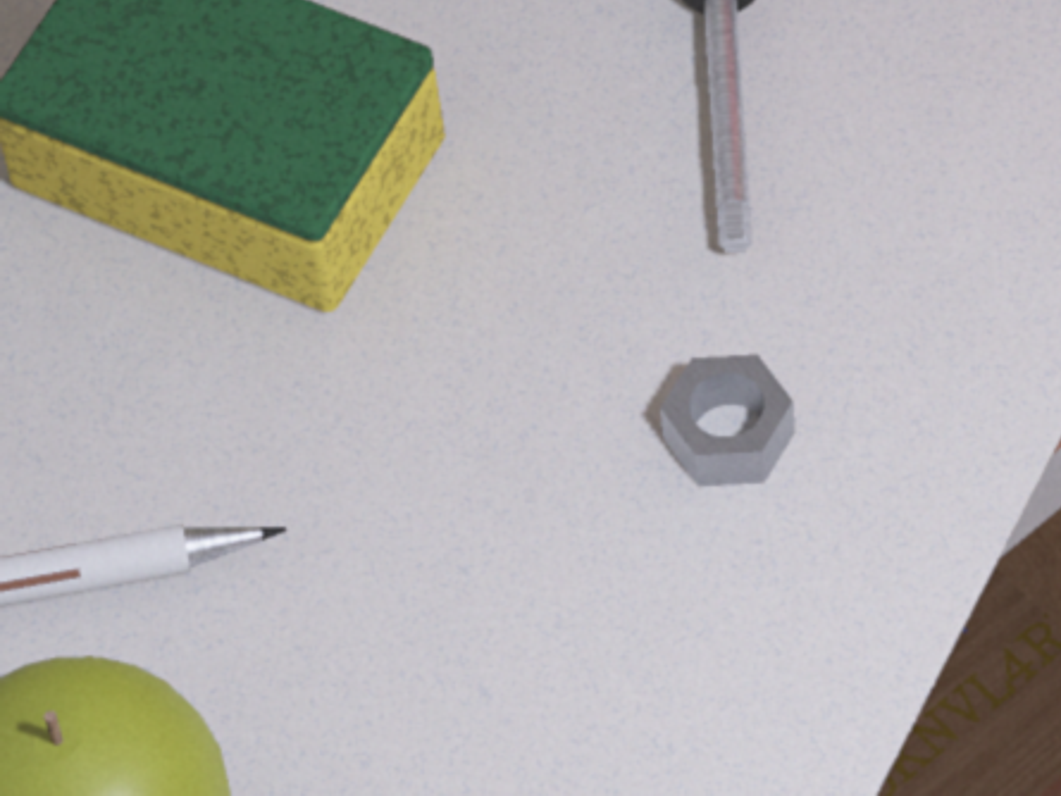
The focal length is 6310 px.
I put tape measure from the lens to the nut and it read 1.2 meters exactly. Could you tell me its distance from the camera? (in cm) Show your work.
Distance = 120.0 cm (from the question)
So the depth is 120.0 cm.
